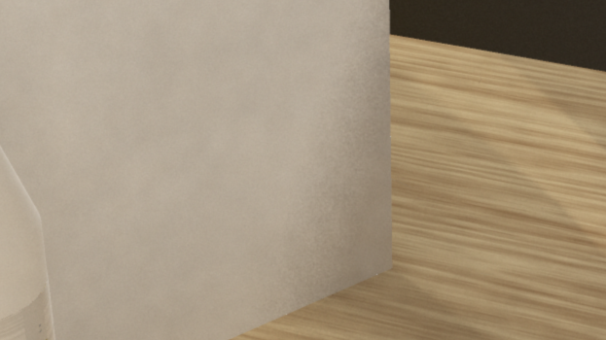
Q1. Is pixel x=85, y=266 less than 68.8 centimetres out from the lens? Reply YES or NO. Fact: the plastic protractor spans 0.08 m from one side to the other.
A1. NO

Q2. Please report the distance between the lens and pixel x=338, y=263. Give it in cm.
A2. 91.7 centimetres

